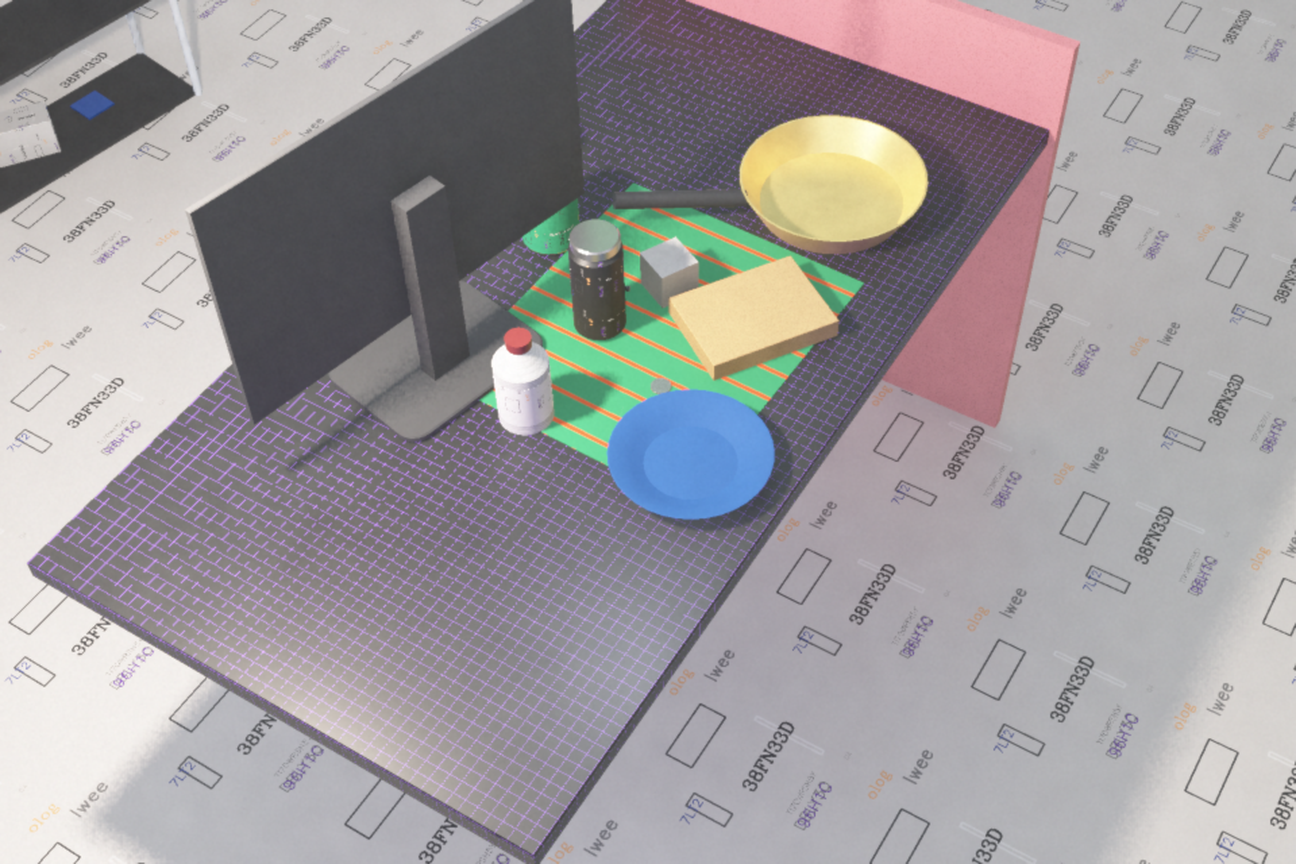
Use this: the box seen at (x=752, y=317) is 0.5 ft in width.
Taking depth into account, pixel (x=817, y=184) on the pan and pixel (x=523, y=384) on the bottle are 1.6 ft apart.
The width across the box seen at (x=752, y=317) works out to 0.5 ft.
